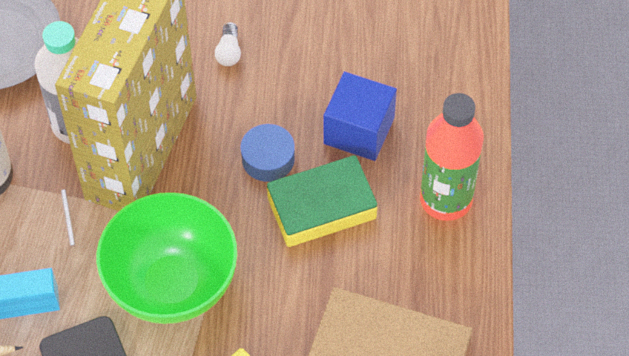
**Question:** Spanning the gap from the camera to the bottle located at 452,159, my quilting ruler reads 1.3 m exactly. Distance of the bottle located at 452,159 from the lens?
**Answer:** 1.3 m.

